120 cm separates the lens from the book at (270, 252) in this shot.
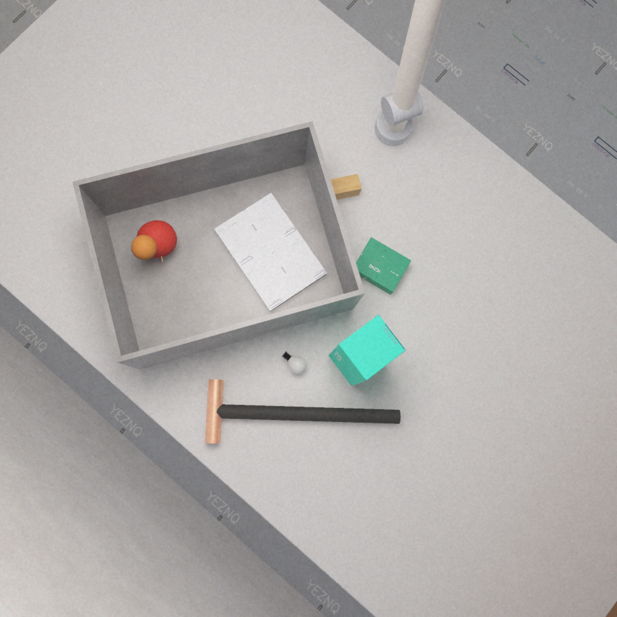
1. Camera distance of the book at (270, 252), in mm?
1200 mm.
